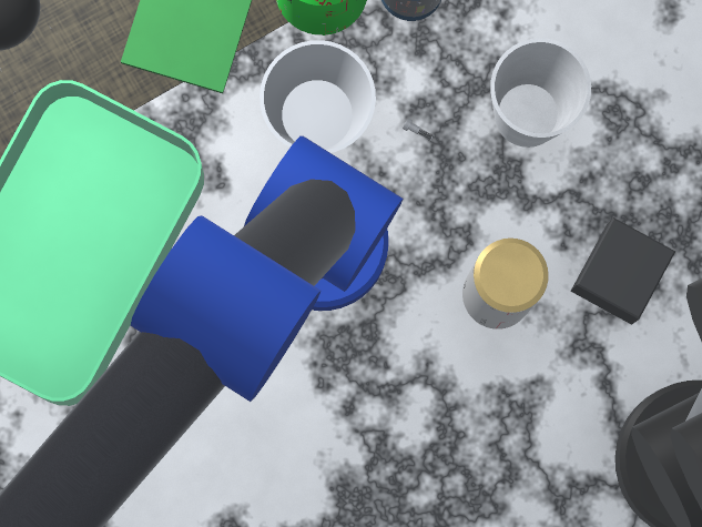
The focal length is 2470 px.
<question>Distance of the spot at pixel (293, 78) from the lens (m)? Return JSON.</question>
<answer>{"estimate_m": 1.87}</answer>
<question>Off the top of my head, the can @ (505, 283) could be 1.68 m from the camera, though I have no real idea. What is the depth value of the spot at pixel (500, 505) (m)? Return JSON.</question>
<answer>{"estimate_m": 1.86}</answer>
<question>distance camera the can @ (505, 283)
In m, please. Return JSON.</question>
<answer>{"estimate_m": 1.74}</answer>
